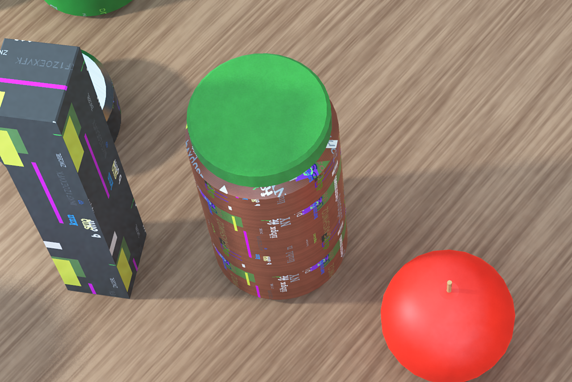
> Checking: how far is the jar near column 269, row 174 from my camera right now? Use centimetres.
approx. 69.9 cm
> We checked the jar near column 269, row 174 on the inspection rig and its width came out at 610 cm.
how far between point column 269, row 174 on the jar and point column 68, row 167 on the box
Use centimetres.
approx. 10 cm
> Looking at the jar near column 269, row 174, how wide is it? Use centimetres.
610 cm can't be right. It looks like about 7.9 cm.
